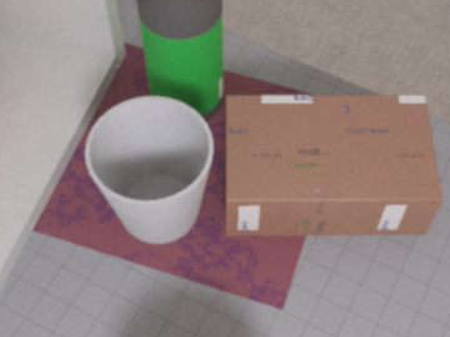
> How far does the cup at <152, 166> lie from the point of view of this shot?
It's roughly 61.7 cm from the lens.
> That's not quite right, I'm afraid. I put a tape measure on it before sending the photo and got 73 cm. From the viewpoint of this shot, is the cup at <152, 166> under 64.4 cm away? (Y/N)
N
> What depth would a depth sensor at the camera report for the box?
67.4 cm.
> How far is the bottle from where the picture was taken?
Depth: 63.9 cm.
